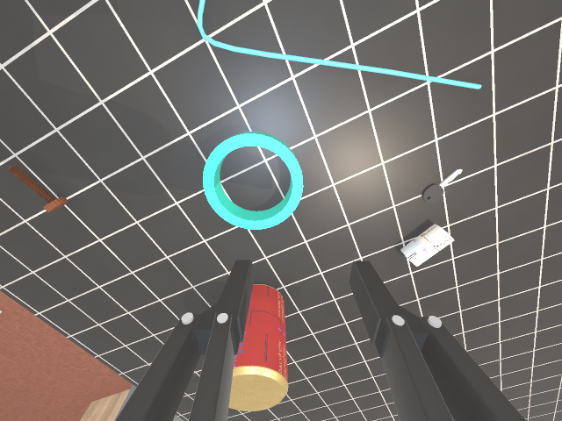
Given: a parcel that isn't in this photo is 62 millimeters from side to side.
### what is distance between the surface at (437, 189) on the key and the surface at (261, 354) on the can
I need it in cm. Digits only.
25.4

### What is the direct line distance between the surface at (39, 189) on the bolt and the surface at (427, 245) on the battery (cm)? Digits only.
41.8

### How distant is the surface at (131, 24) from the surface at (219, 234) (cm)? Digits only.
20.4

